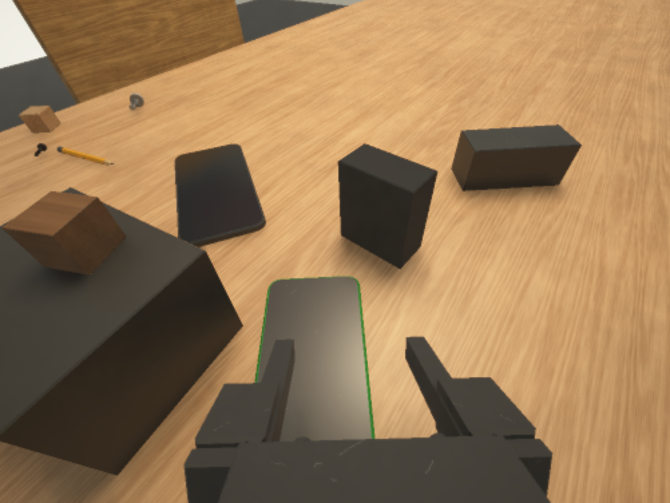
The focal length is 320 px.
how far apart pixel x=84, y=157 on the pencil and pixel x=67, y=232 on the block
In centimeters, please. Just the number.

31.5

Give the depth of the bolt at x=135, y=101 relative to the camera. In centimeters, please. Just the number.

47.1

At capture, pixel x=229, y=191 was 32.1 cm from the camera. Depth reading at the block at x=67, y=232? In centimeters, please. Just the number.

14.4

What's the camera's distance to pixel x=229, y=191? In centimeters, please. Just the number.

32.1

